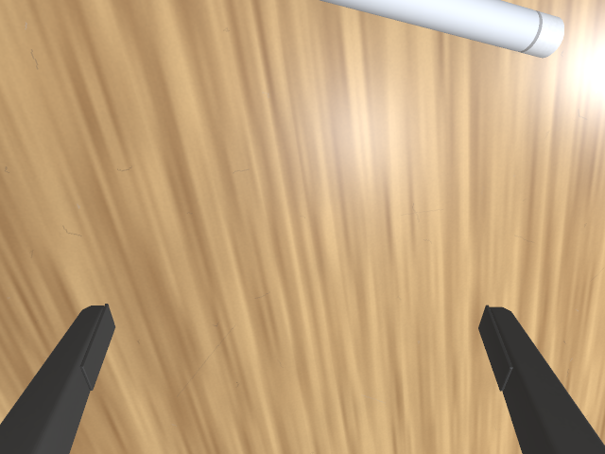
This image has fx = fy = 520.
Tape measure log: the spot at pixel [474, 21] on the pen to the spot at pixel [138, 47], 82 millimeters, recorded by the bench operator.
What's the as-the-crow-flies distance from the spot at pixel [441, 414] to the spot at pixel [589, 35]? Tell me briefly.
144 millimeters
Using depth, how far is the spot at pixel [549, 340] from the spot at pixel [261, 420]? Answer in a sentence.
It comes to 115 millimeters.
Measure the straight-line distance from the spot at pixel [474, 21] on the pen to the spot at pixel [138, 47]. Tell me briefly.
82 millimeters
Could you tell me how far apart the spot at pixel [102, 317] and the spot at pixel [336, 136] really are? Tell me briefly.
76 millimeters
